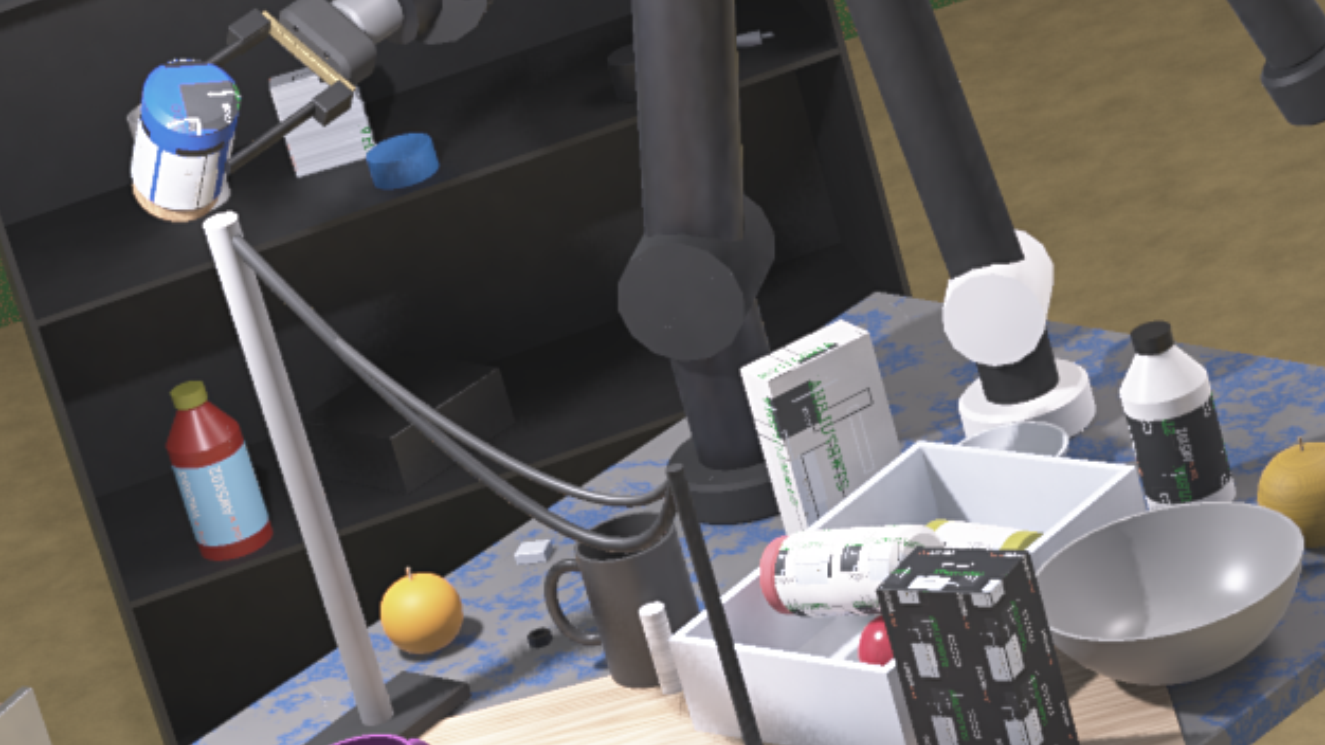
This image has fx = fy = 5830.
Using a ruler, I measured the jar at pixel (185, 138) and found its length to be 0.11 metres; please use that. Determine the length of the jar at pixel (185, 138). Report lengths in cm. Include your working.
Actual span ≈ 11.0 cm (your figure)
No estimate is needed, so the answer is 11.0 cm.
